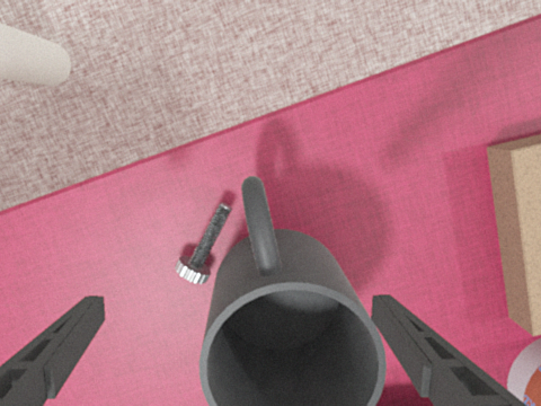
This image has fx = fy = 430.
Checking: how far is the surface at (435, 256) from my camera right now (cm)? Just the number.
24.4
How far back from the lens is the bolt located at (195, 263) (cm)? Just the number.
22.4
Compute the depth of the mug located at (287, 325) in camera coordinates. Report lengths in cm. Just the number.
24.3
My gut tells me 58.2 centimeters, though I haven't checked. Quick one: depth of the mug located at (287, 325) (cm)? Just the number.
24.3
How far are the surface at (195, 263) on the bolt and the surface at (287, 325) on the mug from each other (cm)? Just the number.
6.4
